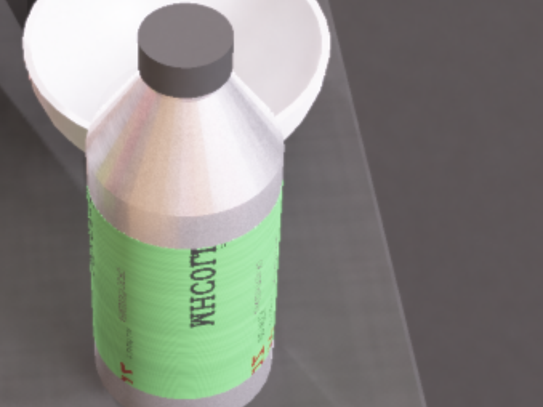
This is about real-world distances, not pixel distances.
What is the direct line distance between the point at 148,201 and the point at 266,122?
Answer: 2 inches
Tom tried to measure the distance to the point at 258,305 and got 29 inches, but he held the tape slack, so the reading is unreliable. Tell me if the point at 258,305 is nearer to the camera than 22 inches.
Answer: nope
